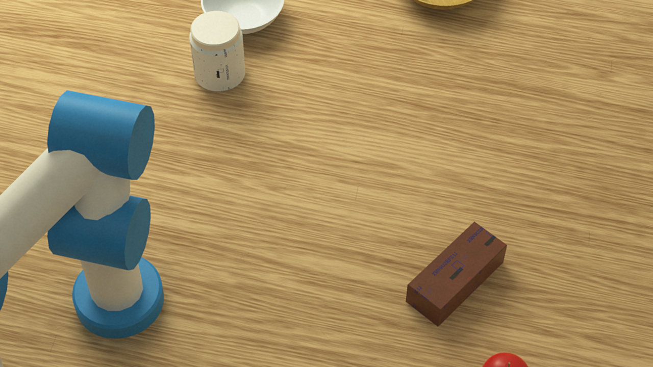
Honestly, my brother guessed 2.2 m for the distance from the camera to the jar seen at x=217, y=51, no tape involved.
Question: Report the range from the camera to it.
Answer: 1.88 m

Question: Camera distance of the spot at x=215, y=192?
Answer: 1.83 m

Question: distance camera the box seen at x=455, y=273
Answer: 1.69 m

